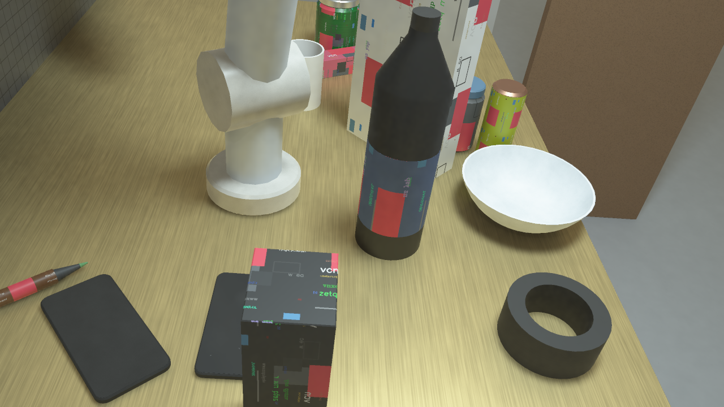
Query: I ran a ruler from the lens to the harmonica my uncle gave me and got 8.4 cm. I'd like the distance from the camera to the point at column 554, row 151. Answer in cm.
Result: Along the camera's viewing axis, the point at column 554, row 151 is 218.6 cm out.
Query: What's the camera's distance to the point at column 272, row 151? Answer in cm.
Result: The range from the camera to the point at column 272, row 151 is 80.3 cm.
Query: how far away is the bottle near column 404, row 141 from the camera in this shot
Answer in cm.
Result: Relative to the camera, the bottle near column 404, row 141 sits at a depth of 67.1 cm.
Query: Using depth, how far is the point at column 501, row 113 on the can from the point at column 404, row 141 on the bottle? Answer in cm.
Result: Between the point at column 501, row 113 on the can and the point at column 404, row 141 on the bottle, the distance is 29.8 cm.
